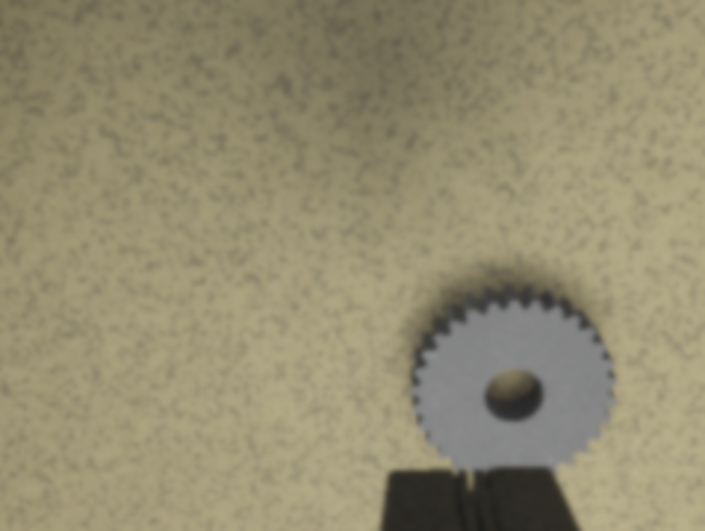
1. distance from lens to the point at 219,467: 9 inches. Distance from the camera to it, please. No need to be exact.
9 inches
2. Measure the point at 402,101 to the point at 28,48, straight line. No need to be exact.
3 inches
